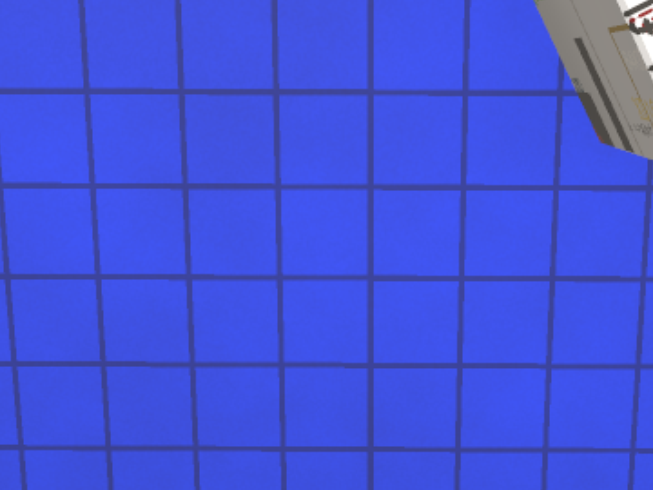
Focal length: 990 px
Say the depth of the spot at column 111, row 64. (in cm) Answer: The scene depth at the spot at column 111, row 64 is 20.4 cm.
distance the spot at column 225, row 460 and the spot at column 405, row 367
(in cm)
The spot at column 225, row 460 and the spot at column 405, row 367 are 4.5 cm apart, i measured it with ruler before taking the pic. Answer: From the spot at column 225, row 460 to the spot at column 405, row 367 it is 4.5 cm.
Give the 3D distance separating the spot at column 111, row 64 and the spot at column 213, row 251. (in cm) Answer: Measured point to point, the spot at column 111, row 64 and the spot at column 213, row 251 are 4.3 cm apart.
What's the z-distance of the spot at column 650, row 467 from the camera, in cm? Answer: The camera is separated from the spot at column 650, row 467 by 21.3 cm.
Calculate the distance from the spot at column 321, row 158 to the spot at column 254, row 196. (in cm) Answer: Measured in 3D, the distance from the spot at column 321, row 158 to the spot at column 254, row 196 is 1.6 cm.
